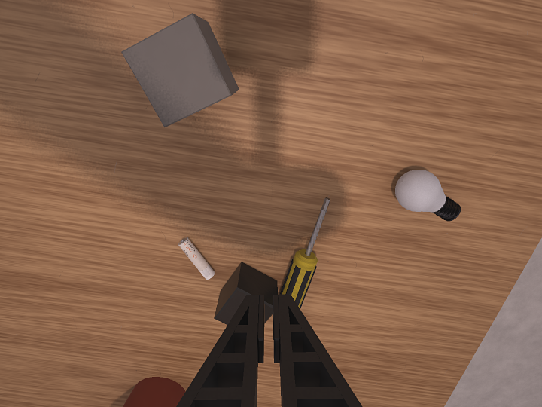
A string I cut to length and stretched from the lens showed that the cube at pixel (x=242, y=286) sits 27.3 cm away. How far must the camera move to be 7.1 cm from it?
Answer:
20.2 cm
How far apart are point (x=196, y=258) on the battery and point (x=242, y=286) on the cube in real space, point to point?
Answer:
5.2 cm
